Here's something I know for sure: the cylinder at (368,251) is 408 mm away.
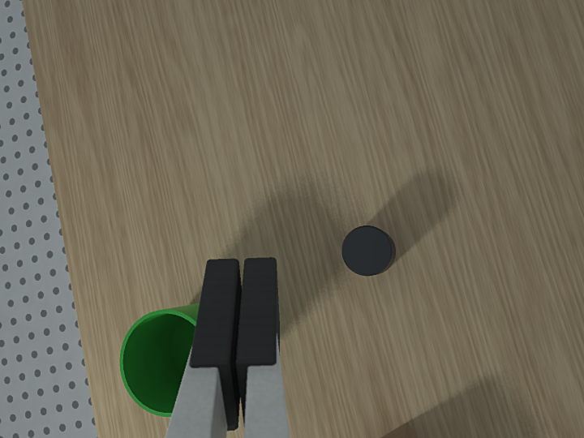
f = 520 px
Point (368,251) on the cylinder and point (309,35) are 210 mm apart.
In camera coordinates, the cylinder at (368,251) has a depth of 408 mm.
